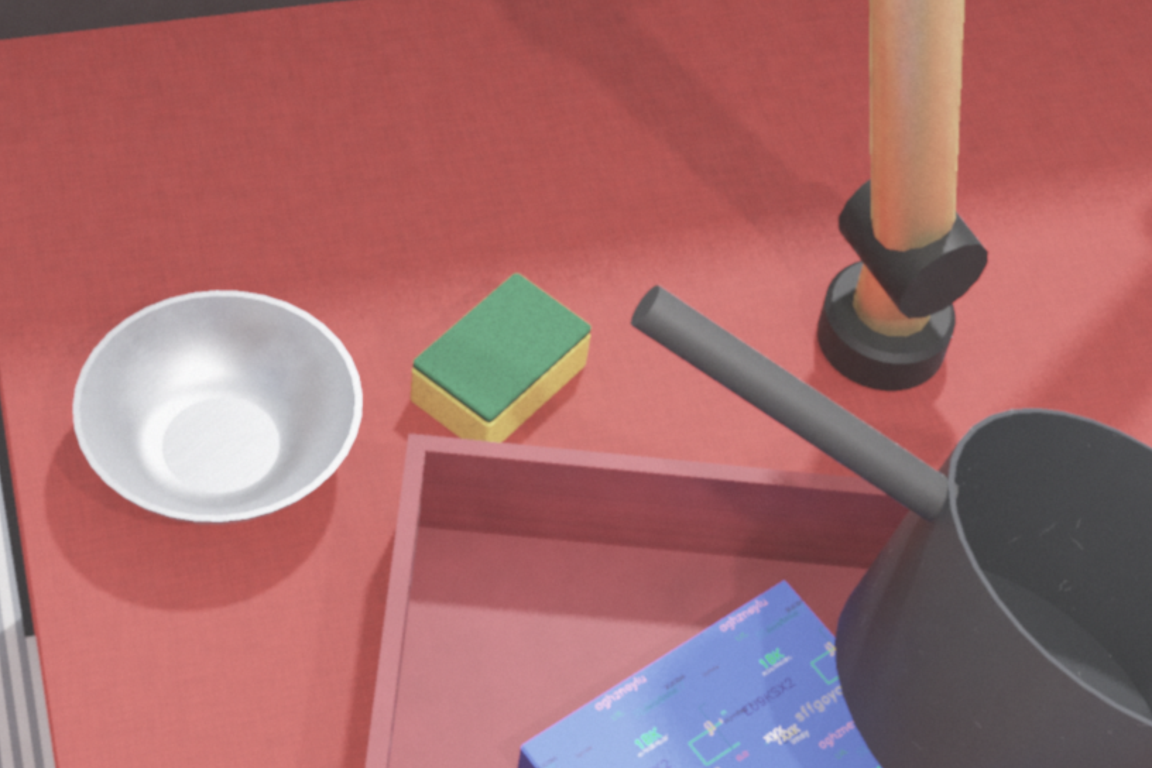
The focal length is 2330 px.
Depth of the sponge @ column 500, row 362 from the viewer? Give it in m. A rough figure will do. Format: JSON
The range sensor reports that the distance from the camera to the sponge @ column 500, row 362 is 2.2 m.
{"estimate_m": 2.2}
